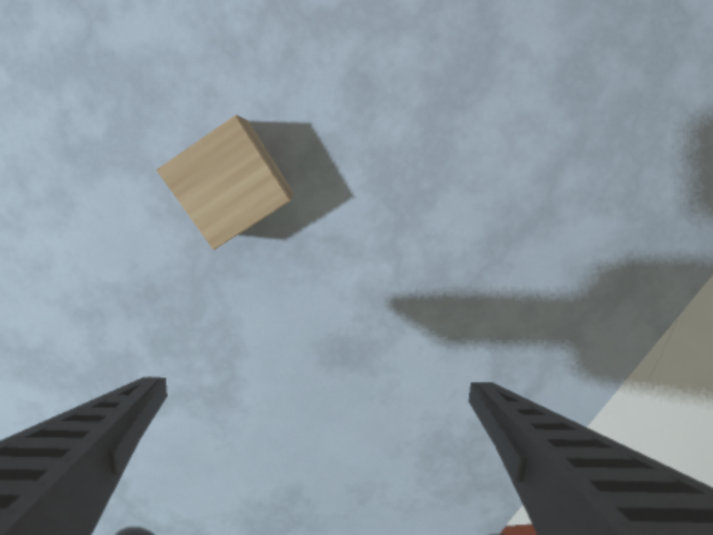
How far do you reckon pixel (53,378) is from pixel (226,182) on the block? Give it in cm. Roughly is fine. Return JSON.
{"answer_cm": 14}
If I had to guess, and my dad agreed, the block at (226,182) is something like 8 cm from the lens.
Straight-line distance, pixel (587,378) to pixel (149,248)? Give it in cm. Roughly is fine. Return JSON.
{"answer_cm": 21}
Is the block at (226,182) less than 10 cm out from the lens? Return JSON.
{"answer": false}
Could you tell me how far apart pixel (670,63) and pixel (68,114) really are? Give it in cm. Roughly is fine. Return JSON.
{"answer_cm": 24}
